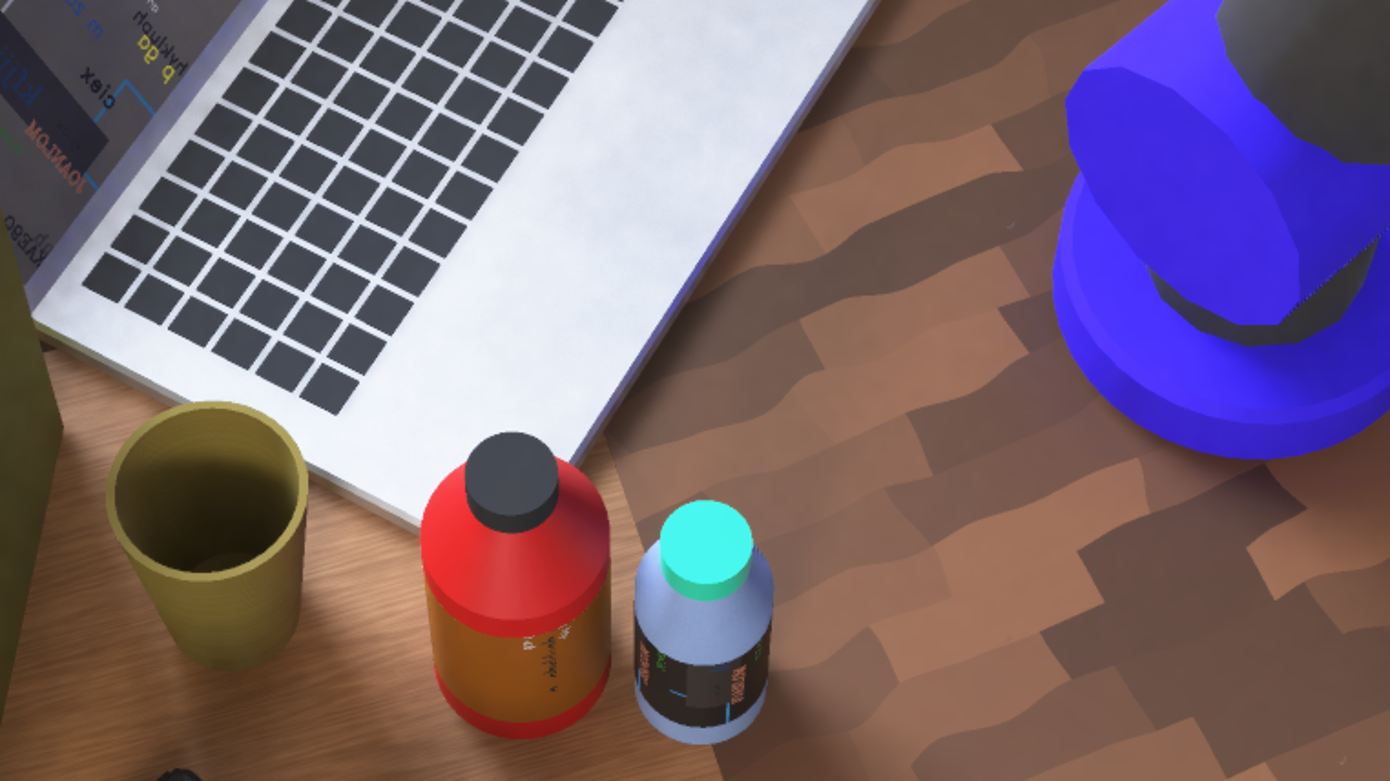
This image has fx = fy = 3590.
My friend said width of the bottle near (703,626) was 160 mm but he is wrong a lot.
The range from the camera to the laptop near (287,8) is 1393 mm.
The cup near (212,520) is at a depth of 1263 mm.
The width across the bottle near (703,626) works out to 44 mm.
